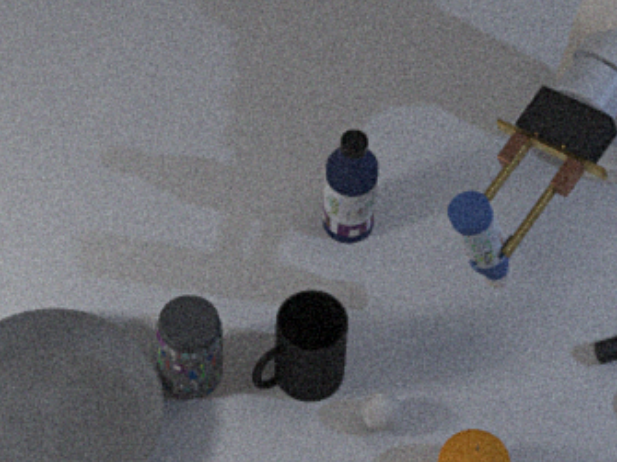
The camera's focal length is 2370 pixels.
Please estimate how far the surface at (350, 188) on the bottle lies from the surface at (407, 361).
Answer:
0.6 ft
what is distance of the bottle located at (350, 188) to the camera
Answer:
8.4 ft
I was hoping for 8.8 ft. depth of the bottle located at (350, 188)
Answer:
8.4 ft
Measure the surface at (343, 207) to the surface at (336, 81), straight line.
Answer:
0.8 ft
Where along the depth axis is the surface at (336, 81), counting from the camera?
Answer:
9 ft
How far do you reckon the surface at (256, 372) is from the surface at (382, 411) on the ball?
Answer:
0.5 ft
